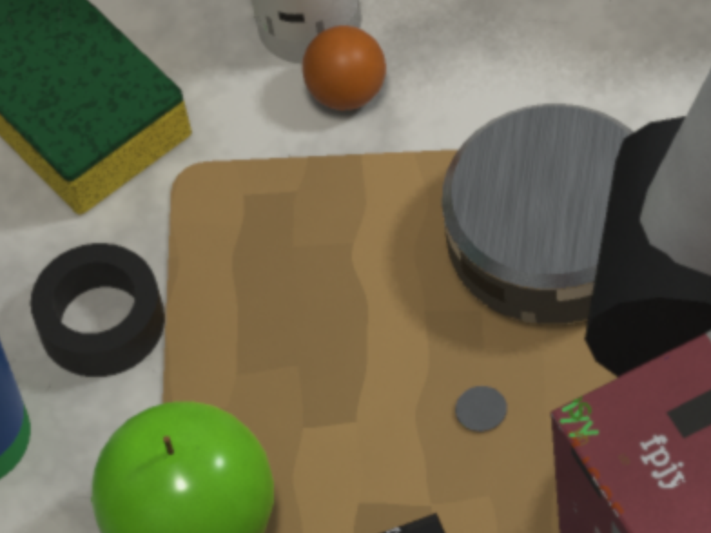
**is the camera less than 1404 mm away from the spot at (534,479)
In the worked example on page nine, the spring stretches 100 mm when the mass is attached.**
Yes

